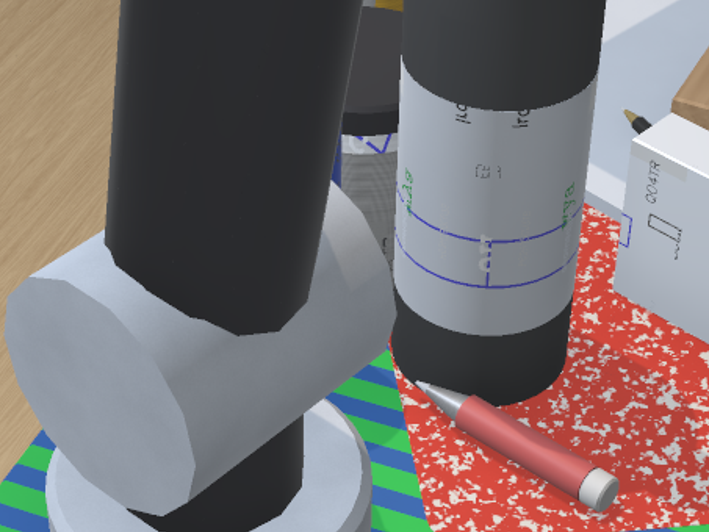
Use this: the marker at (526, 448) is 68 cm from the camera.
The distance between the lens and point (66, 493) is 63 cm.
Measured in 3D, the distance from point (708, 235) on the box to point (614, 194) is 10 cm.
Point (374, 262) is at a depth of 60 cm.
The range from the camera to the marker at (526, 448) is 68 cm.
